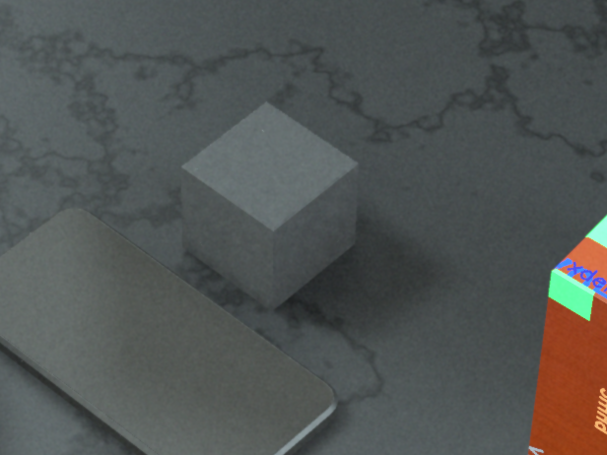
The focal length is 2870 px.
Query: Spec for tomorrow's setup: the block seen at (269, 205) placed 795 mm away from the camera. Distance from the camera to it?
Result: 1065 mm
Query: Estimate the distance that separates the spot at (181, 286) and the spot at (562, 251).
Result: 150 mm
